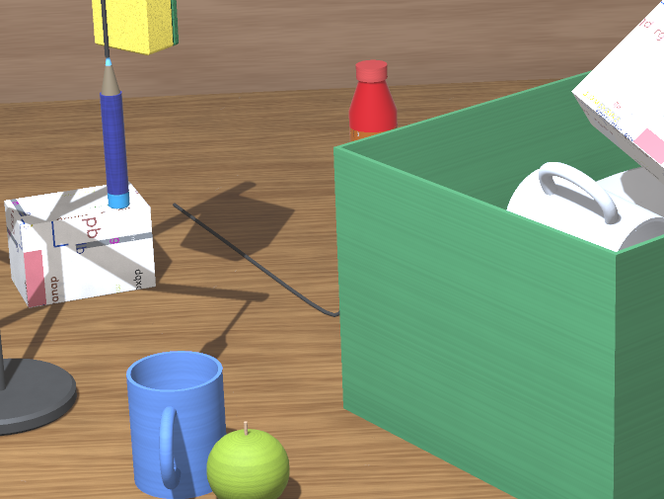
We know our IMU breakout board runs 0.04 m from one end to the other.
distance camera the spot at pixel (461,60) Approx. 2.53 m
